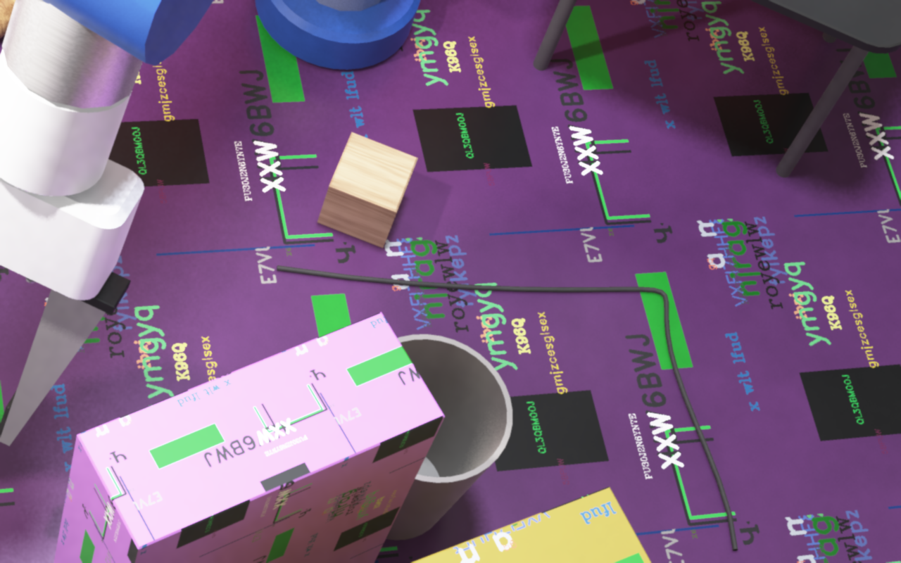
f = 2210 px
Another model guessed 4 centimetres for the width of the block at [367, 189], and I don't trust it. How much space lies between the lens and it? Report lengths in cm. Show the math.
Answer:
Physical size ~ 4.1 cm
Endpoints: (333, 176), (400, 203)
Apparent size = sqrt((400 - 333)**2 + (203 - 176)**2) = 72 px
Depth = focal length * physical size / apparent size = 2210 * 4.1 / 72 = 125.8 cm
